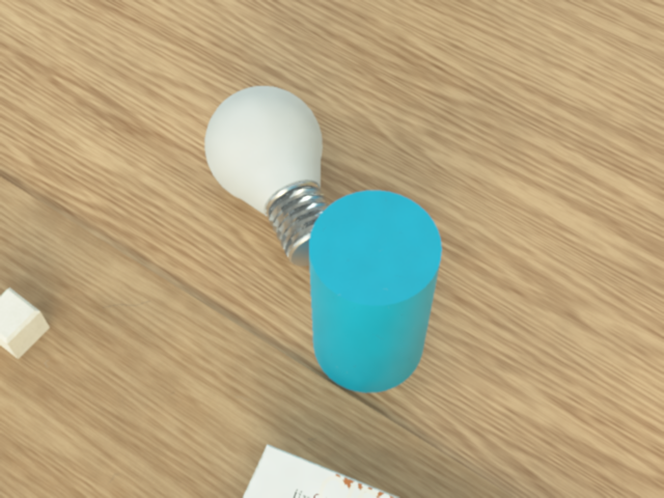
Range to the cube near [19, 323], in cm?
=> 39.4 centimetres
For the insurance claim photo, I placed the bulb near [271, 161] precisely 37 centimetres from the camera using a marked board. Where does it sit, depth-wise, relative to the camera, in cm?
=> 37 centimetres
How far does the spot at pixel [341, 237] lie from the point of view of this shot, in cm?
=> 31.5 centimetres
